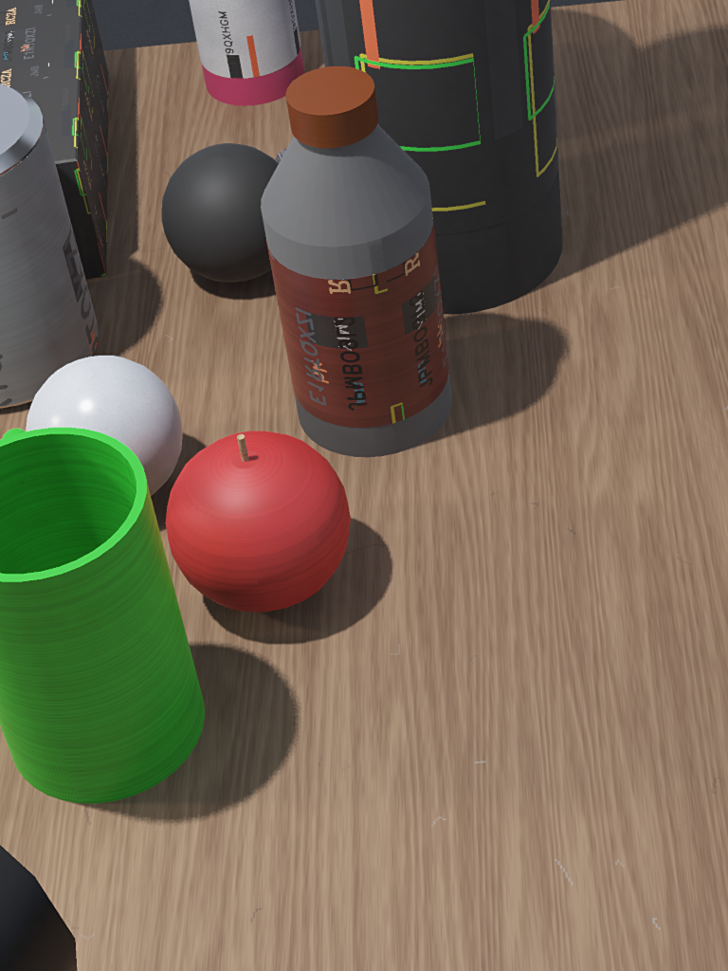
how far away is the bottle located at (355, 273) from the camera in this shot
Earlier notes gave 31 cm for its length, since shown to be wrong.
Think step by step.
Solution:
Physical size ≈ 14.7 cm
Edge pixels: (323, 67), (389, 454)
Apparent size = √((389 - 323)² + (454 - 67)²) = 393 px
Focal length ≈ 1950 px
Distance = focal length · physical size / apparent size = 1950 · 14.7 / 393 = 72.9 cm
